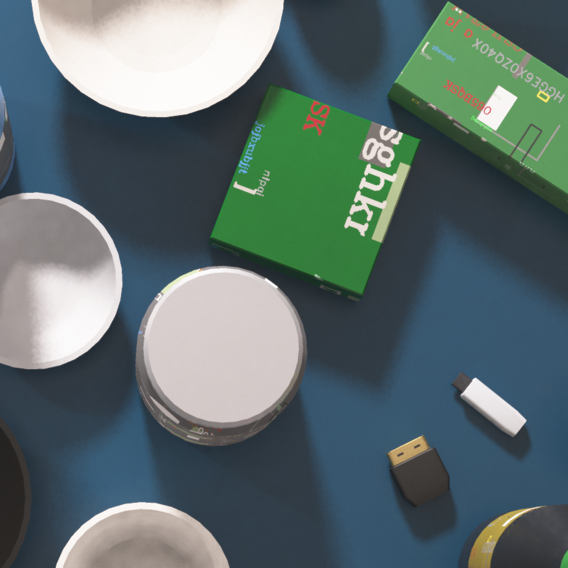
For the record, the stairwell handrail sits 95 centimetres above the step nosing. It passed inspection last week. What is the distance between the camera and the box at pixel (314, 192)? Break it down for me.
Actual span ≈ 7.9 cm
Edges: (238, 163), (390, 221)
Span in pixels = √((390 - 238)² + (221 - 163)²) = 163 px
Focal length ≈ 2650 px
Depth = focal length × actual span / span in pixels = 2650 × 7.9 / 163 = 128.4 cm
